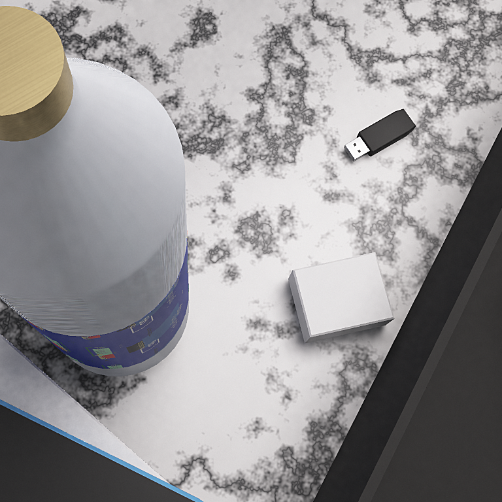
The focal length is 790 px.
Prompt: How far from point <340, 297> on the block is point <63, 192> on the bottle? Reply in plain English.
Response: It's about 27.7 cm.

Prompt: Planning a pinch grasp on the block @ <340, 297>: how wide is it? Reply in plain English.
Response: Approximately 5.5 cm.

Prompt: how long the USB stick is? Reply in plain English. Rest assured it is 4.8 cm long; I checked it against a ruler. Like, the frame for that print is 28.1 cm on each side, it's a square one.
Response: It's 4.8 cm, as stated.

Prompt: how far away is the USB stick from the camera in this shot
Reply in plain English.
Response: The depth is 52.3 cm.

